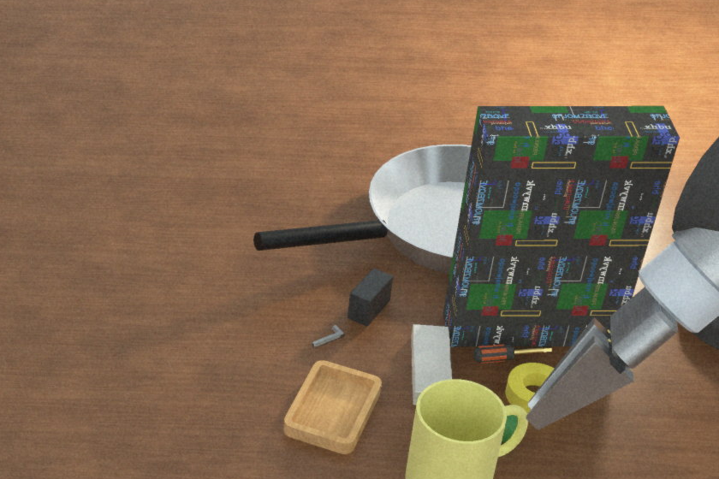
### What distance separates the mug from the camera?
about 1.2 m

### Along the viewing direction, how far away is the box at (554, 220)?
about 1.31 m

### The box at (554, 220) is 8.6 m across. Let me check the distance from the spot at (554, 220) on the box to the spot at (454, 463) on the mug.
about 0.29 m

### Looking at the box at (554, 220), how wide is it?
It looks closer to 0.2 m, so I'd double-check that 8.6 m.

